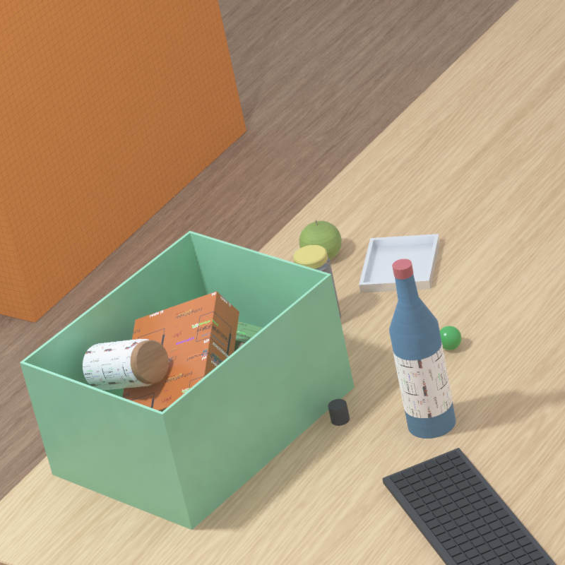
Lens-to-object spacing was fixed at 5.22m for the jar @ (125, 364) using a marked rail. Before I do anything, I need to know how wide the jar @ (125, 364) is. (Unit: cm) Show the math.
Depth = 522.0 cm (given)
Edges: (123, 341), (127, 387)
Size in pixels = √((127 - 123)² + (387 - 341)²) = 46 px
Focal length ≈ 2670 px
Real size = depth × size in pixels / focal length = 522.0 × 46 / 2670 = 9.0 cm
